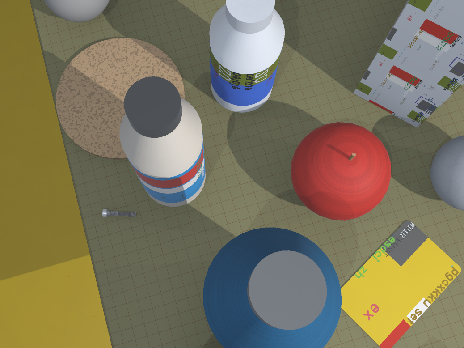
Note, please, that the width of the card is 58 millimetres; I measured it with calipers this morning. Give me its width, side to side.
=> 58 millimetres.
